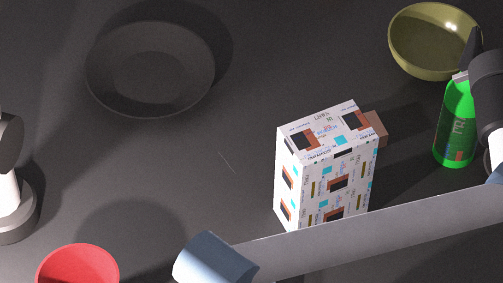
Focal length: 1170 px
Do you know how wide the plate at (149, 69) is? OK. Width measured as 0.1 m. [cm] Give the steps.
True span ≈ 10.0 cm (your figure)
There's nothing to calculate: the width is 10.0 cm.
